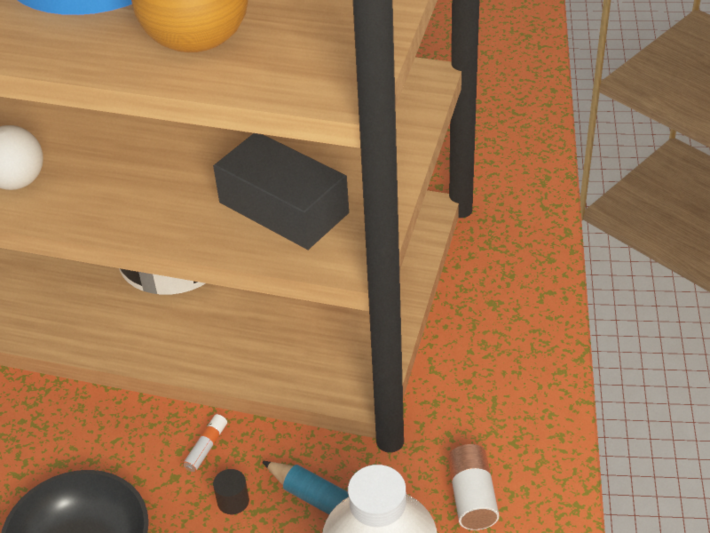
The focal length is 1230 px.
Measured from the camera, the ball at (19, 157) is 798 mm away.
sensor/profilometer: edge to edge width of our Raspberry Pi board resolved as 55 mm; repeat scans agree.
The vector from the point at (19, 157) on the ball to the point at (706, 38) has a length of 1599 mm.
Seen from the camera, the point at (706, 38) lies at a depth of 2127 mm.
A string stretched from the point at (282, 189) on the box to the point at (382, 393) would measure 148 mm.
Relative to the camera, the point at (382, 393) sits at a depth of 797 mm.
